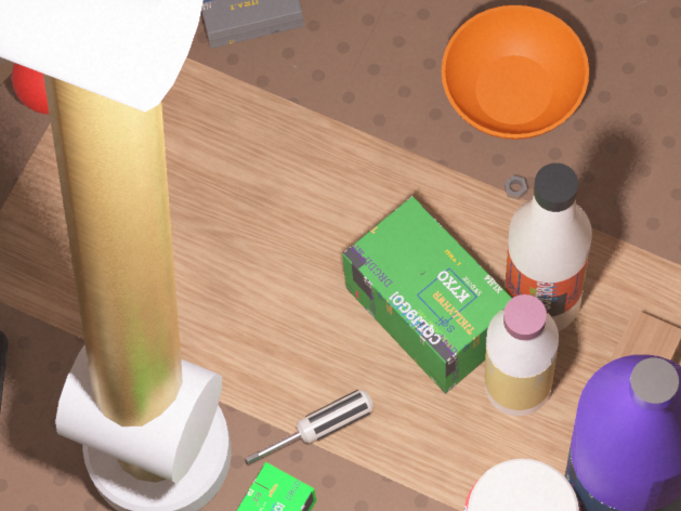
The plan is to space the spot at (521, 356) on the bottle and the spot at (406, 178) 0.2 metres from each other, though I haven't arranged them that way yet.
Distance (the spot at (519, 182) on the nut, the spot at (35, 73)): 0.4 metres
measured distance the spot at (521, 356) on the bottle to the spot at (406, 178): 0.25 metres
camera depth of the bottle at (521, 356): 1.61 metres
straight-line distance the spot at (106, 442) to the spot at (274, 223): 0.29 metres
